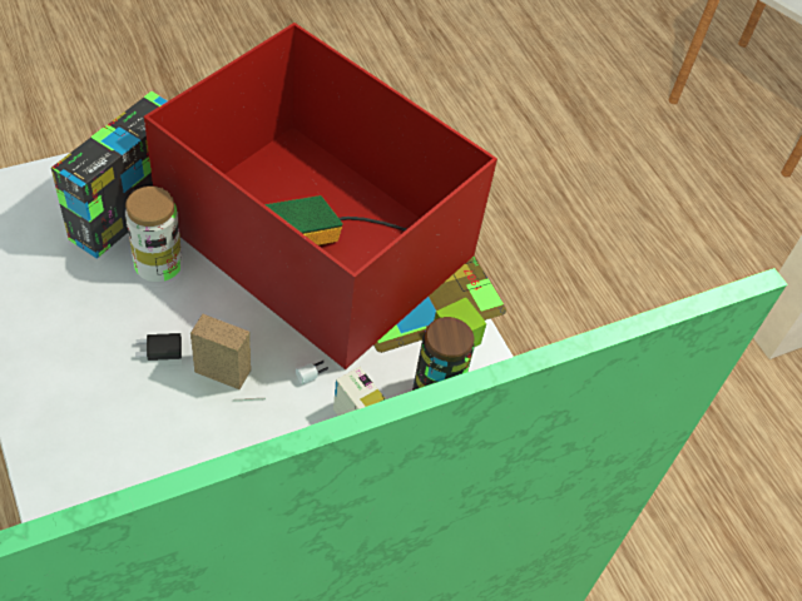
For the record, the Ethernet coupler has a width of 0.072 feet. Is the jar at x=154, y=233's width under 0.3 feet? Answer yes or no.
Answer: Yes
